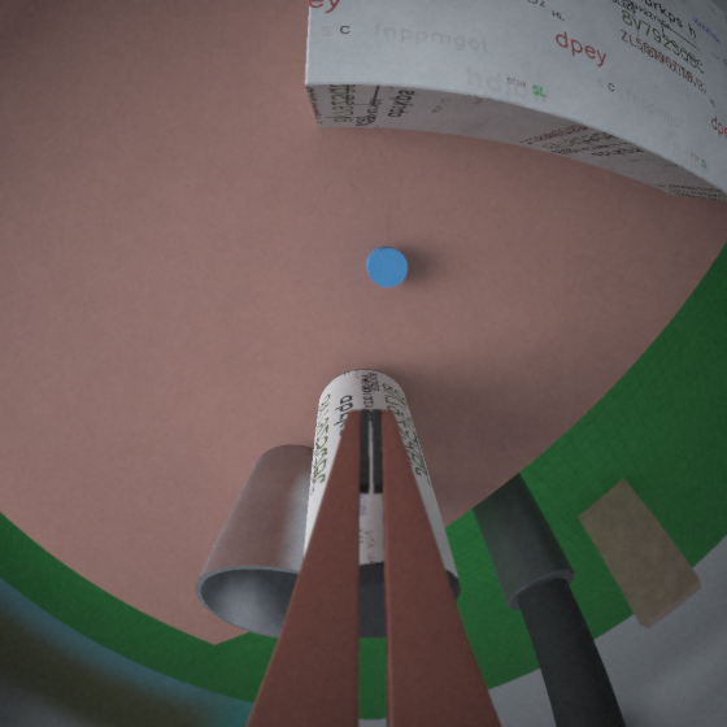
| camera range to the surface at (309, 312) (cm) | 18.9 |
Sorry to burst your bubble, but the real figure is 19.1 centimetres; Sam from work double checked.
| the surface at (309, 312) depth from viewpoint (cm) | 19.1 |
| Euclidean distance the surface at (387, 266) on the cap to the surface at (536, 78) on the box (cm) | 11.3 |
